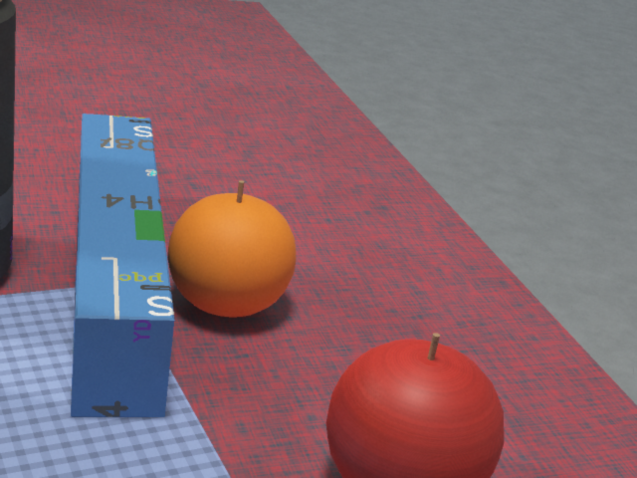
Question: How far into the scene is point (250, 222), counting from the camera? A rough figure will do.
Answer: 46 centimetres.

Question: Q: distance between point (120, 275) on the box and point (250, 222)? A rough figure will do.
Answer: I'd say 7 centimetres.

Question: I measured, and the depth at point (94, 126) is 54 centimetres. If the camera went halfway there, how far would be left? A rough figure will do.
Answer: It works out to 27 centimetres.

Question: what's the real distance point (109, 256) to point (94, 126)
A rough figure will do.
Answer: 14 centimetres

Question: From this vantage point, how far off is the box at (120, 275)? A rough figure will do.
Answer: 41 centimetres from the camera.

